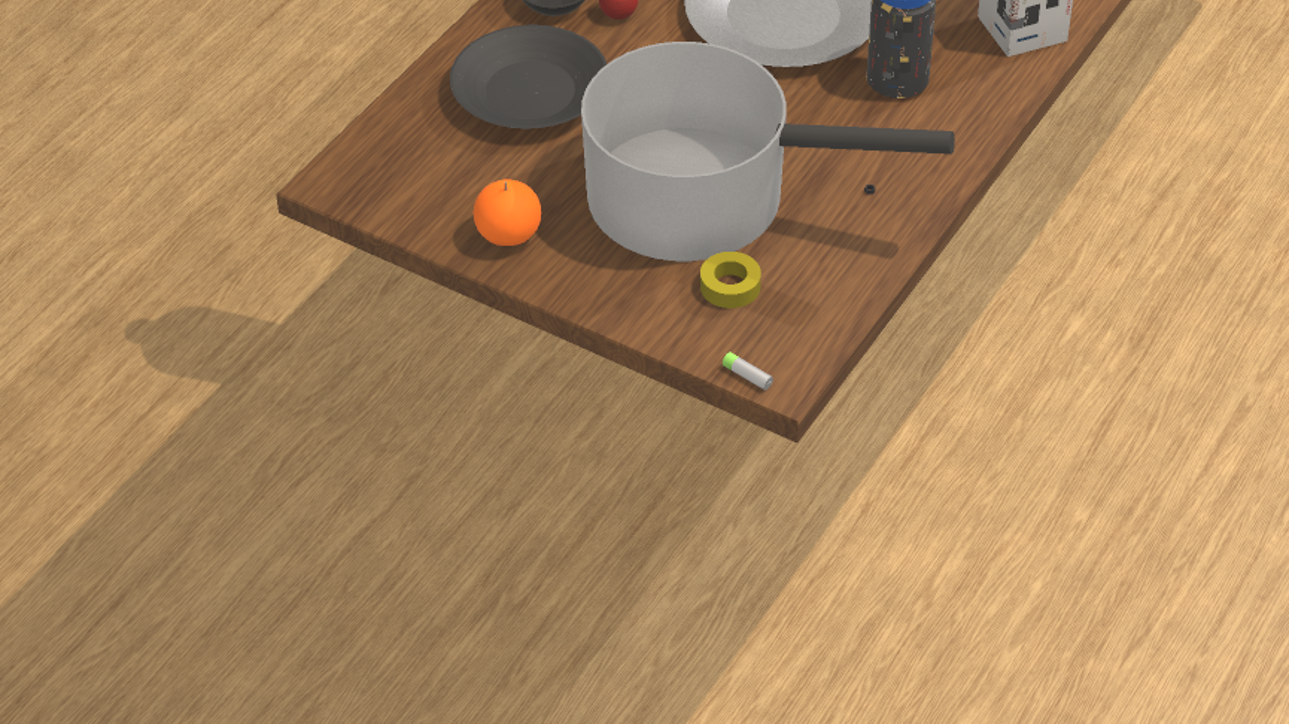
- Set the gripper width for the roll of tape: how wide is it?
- 0.06 m
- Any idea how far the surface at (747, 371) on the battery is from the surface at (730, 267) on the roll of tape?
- 0.14 m
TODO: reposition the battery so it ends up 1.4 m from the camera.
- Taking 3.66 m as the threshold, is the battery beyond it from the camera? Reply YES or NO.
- NO
